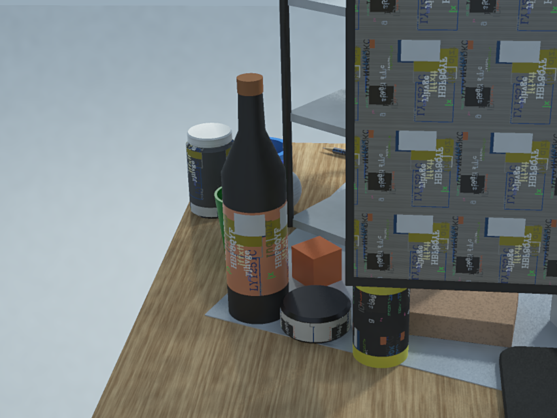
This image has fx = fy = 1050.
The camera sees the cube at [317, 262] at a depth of 132.7cm.
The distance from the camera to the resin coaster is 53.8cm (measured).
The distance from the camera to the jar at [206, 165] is 149.8cm.
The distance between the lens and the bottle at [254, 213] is 120.8cm.
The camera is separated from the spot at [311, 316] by 122cm.
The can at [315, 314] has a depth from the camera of 122.4cm.
